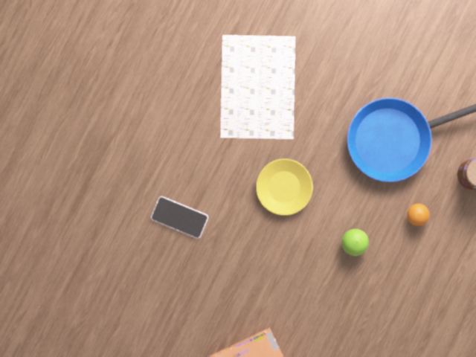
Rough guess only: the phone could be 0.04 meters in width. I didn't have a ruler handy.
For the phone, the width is 0.07 meters.
